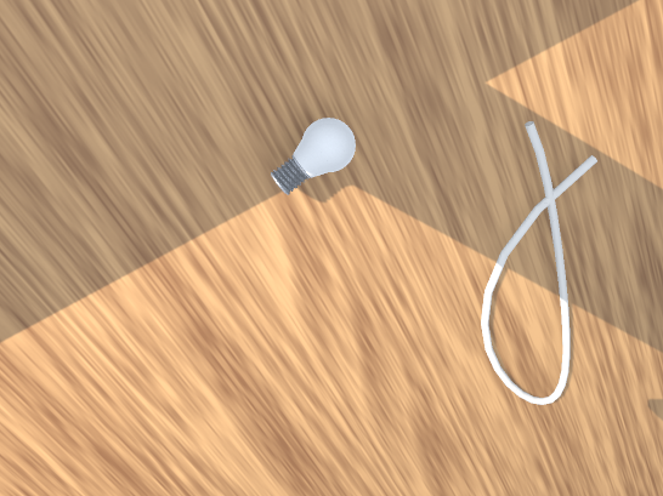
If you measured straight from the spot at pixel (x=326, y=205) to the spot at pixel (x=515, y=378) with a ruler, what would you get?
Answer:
18.2 cm
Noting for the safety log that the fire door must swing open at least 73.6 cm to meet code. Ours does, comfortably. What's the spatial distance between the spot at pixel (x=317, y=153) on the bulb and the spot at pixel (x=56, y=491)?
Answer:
25.2 cm
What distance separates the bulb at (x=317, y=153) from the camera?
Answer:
29.5 cm
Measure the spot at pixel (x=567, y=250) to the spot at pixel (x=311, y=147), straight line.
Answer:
17.7 cm
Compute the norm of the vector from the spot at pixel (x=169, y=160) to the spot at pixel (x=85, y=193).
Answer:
4.1 cm
